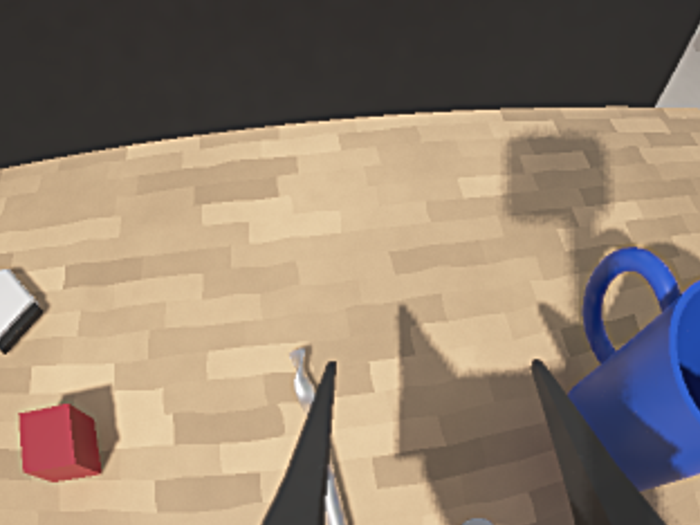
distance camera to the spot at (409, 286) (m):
0.268
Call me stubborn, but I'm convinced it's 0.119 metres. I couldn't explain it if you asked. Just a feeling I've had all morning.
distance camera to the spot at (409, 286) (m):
0.268
